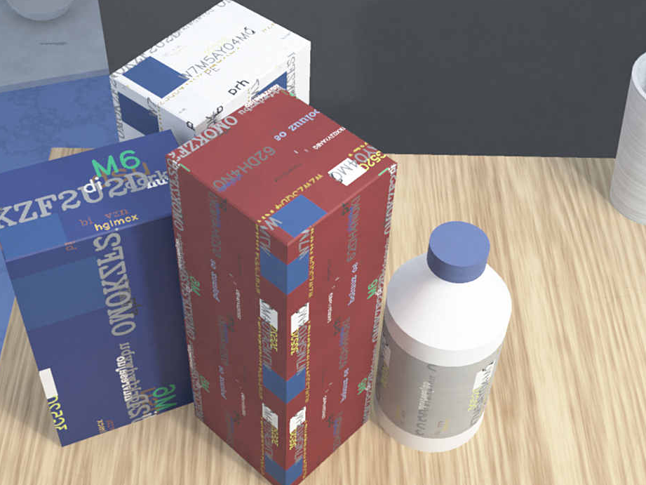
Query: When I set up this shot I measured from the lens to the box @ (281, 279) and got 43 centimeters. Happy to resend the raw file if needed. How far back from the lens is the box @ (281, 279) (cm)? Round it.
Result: According to the information above, 43 centimeters.
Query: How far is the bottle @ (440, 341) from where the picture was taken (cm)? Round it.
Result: It's 51 centimeters away.
